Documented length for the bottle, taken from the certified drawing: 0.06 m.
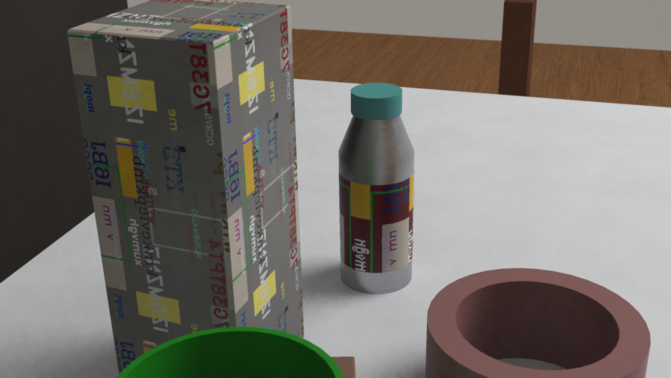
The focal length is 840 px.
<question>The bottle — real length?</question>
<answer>0.06 m.</answer>
